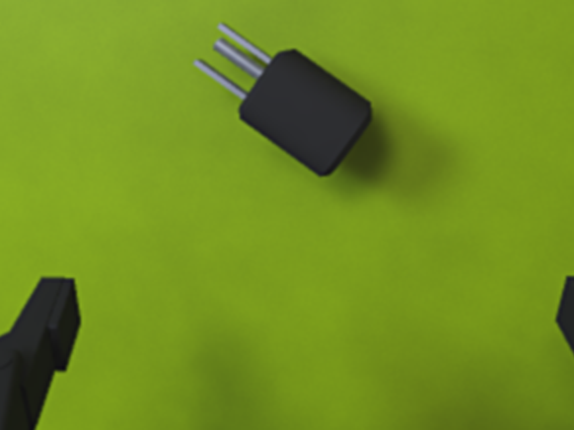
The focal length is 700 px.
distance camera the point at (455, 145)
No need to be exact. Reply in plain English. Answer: Along the camera's viewing axis, the point at (455, 145) is 22 cm out.
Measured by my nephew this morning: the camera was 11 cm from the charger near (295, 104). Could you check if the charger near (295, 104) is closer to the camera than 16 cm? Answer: Yes.
